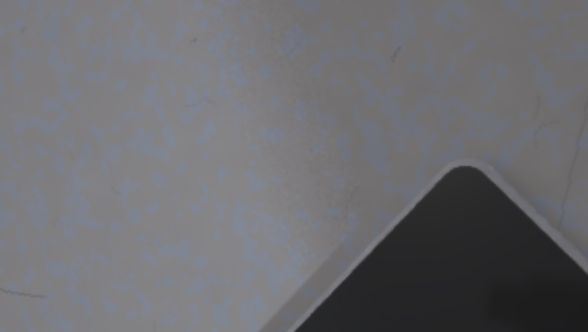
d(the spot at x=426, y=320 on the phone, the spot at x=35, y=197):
162 mm
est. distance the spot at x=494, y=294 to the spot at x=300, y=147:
78 mm
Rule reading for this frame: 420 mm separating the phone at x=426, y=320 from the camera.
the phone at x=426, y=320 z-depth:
420 mm
